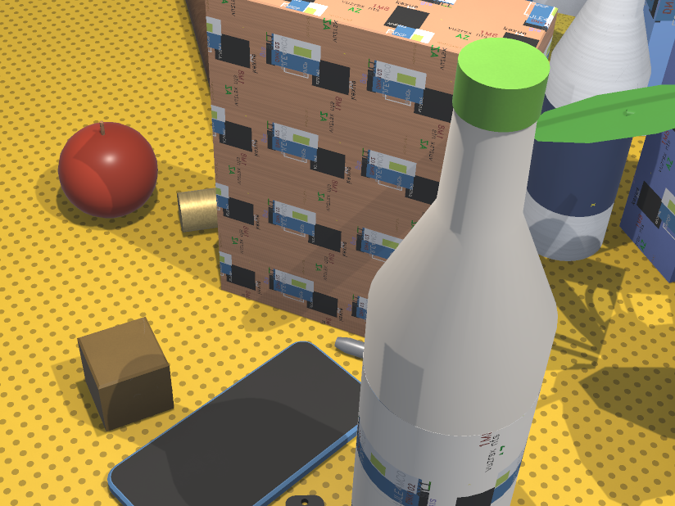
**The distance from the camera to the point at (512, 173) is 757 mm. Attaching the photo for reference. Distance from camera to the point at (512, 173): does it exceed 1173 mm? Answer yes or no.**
no

